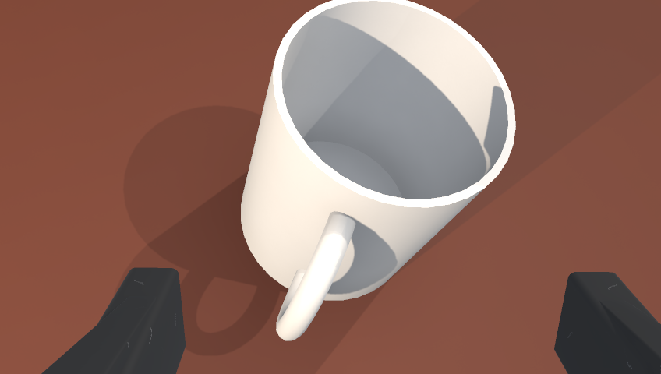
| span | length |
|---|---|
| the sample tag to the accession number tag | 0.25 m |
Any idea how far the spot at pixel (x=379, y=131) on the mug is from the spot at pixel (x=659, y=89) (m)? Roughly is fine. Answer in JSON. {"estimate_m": 0.23}
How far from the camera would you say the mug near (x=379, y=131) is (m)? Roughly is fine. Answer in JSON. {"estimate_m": 0.3}
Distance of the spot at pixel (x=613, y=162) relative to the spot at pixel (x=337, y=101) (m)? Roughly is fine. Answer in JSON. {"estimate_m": 0.19}
